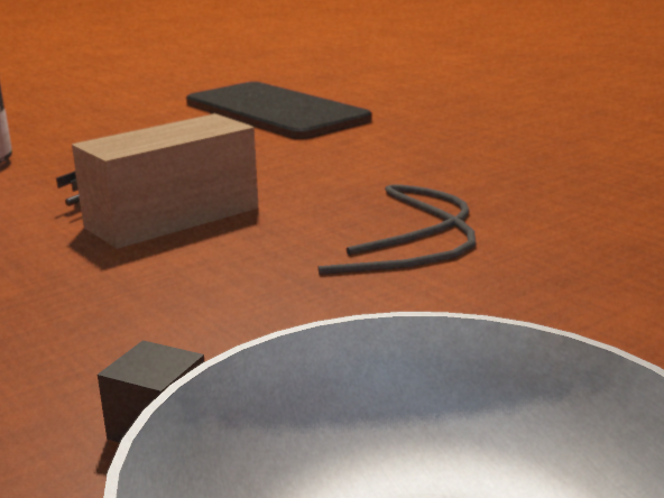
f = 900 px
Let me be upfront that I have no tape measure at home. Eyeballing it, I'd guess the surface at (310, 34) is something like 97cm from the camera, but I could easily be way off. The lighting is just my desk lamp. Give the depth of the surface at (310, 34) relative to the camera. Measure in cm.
106.7 centimetres

